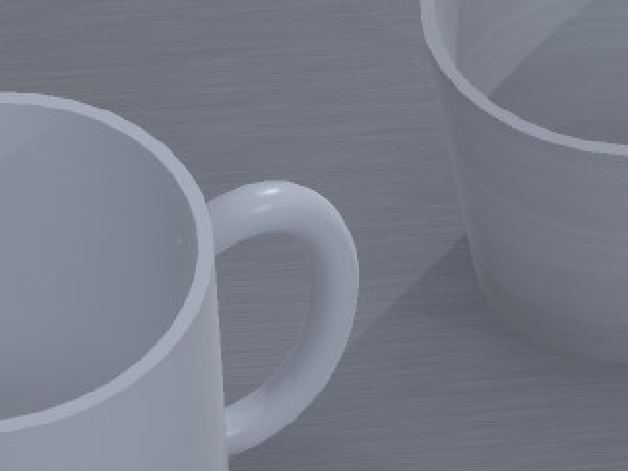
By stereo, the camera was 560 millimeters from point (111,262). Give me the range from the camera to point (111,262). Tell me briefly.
Depth: 560 millimeters.

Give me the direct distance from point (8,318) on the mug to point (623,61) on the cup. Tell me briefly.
Straight line: 151 millimeters.

